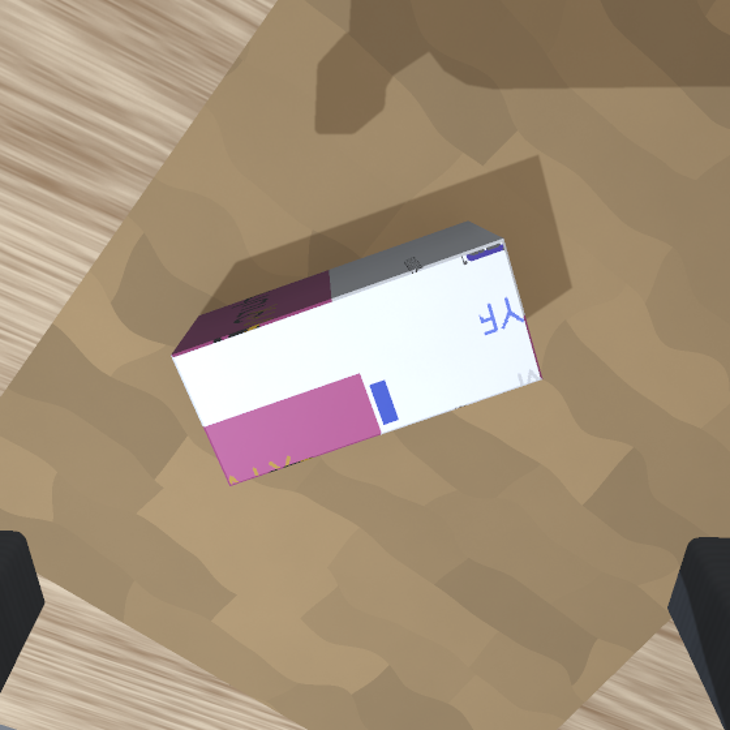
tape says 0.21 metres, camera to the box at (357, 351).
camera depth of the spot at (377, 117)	0.241 metres
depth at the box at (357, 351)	0.21 metres
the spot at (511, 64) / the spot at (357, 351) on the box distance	0.114 metres
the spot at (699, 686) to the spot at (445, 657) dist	0.121 metres
